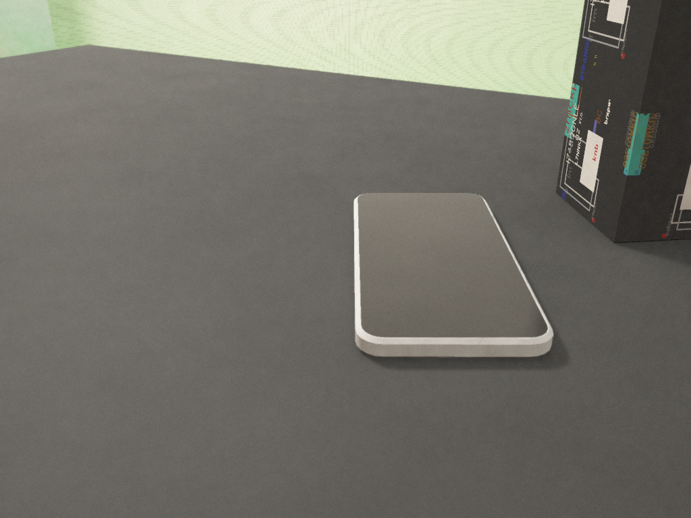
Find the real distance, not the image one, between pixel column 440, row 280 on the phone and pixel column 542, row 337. 50 millimetres
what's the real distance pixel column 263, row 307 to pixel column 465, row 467 109 millimetres
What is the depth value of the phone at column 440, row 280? 258 millimetres
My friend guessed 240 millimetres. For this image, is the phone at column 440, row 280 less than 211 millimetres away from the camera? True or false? false
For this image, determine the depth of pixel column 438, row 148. 450 millimetres
